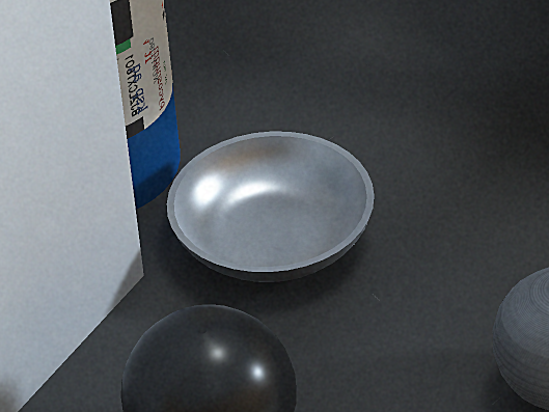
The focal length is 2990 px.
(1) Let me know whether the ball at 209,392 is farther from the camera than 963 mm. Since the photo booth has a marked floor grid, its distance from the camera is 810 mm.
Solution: No
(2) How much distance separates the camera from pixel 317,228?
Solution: 912 mm
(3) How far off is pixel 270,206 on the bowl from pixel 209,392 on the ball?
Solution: 123 mm
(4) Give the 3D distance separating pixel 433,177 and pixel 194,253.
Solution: 87 mm
